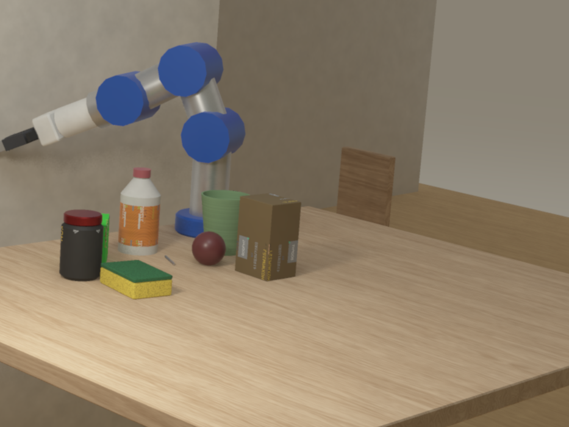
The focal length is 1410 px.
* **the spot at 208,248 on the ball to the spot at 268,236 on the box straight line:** 0.11 meters
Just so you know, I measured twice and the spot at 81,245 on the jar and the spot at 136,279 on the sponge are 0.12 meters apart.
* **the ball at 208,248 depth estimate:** 2.24 meters
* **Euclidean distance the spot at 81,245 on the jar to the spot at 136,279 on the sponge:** 0.12 meters
